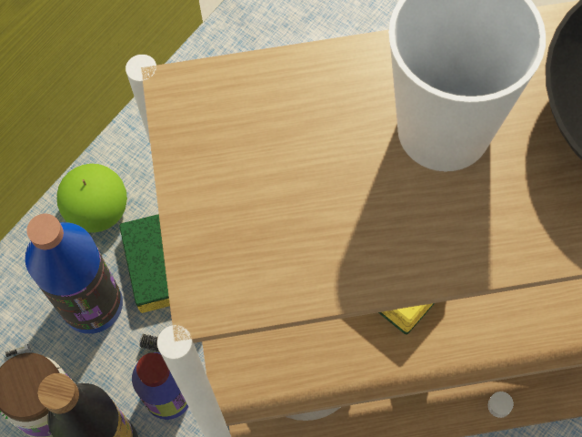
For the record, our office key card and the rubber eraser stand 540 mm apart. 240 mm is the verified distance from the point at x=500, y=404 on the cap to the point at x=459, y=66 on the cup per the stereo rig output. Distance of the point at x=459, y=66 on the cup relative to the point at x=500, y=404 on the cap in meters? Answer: 0.24 m
